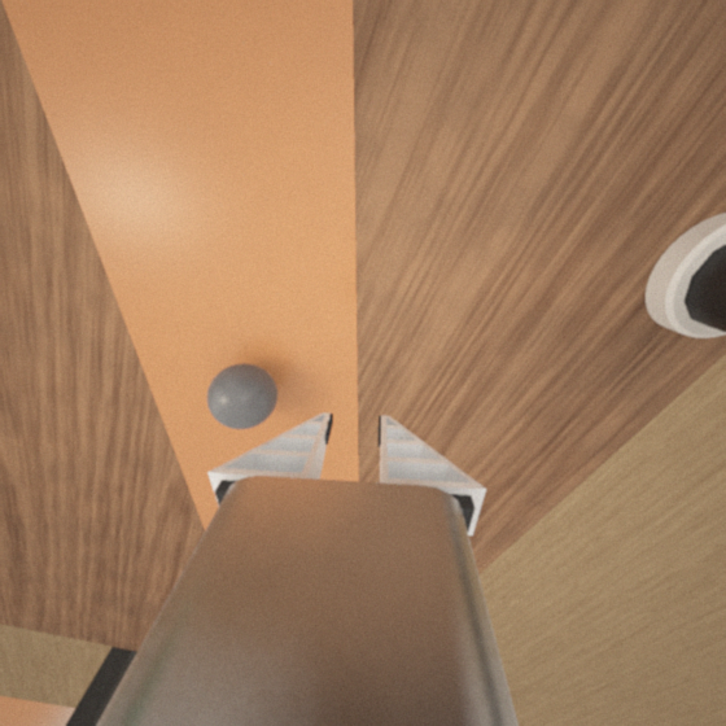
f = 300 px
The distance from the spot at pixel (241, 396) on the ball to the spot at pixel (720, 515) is 212 centimetres.
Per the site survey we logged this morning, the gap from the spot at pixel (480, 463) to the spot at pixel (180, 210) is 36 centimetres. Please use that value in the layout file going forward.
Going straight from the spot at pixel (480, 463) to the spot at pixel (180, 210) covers 36 centimetres.
